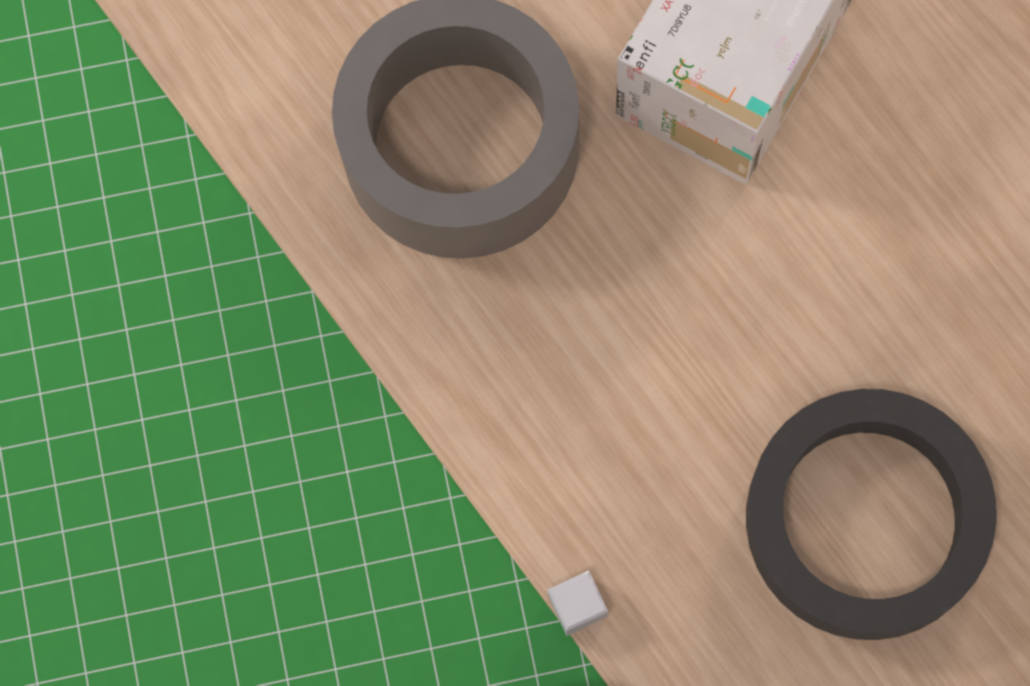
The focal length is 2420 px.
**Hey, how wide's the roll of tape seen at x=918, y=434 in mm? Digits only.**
104

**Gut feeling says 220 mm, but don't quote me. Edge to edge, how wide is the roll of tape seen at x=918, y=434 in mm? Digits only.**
104

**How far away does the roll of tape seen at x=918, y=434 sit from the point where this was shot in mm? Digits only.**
1031

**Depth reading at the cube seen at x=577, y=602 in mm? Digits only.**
1015

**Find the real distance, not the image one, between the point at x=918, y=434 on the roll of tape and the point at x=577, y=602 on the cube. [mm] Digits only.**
161

